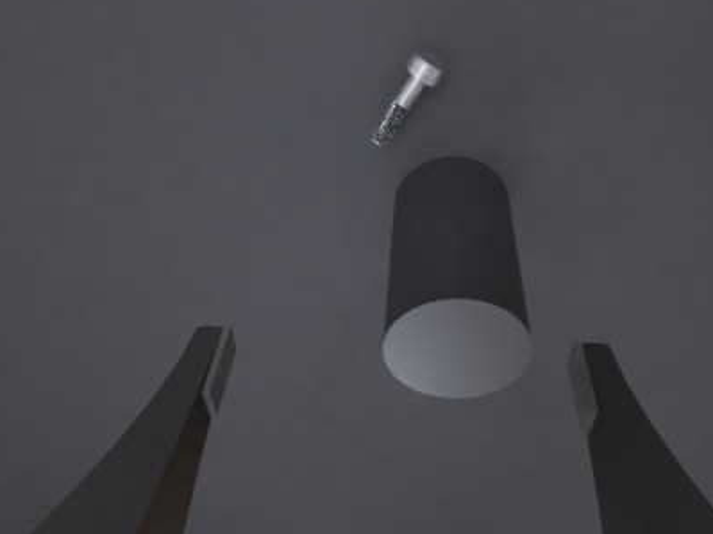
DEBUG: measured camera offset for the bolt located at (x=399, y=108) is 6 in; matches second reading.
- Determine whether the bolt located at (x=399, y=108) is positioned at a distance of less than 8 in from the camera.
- yep
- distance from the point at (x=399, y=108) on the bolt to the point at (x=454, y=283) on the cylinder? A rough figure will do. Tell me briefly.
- It comes to 2 in.
